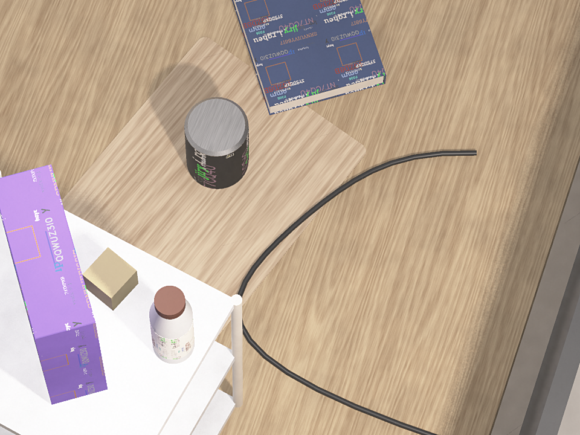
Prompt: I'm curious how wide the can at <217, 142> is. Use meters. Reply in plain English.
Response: Around 0.07 m, I'd say.

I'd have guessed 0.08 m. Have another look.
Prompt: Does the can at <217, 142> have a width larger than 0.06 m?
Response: Yes.

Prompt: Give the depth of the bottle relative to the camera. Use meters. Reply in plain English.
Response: About 2.35 m.

